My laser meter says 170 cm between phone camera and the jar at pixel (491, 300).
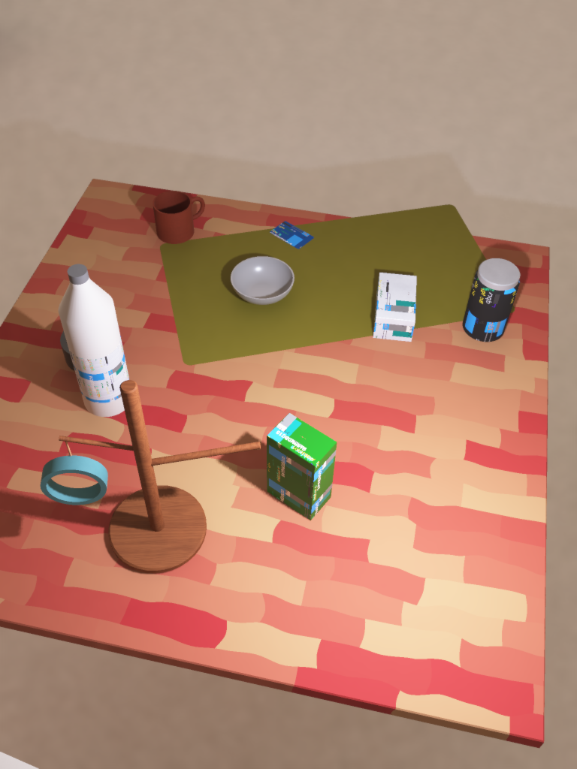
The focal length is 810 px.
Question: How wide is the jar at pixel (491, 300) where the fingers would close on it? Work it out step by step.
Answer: Distance = 170.0 cm (your figure)
Edge pixels: (470, 293), (512, 306)
Apparent size = √((512 - 470)² + (306 - 293)²) = 44 px
True size = distance · apparent size / focal length = 170.0 · 44 / 810 = 9.2 cm
